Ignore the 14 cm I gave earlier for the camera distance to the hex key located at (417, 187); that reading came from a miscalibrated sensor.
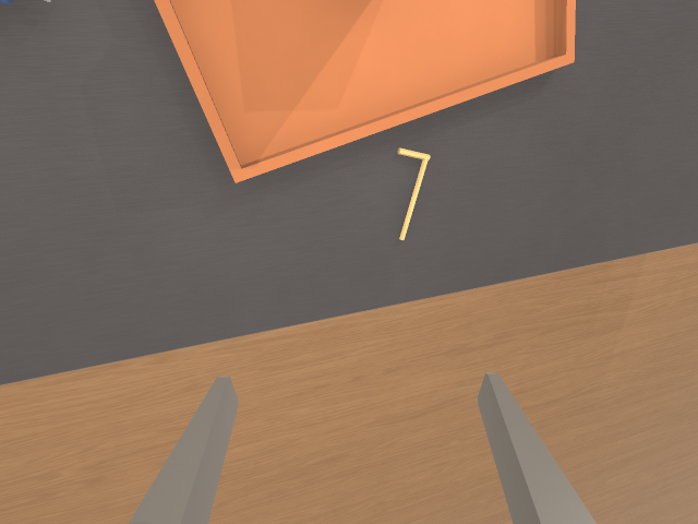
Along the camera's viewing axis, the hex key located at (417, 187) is 28.7 cm out.
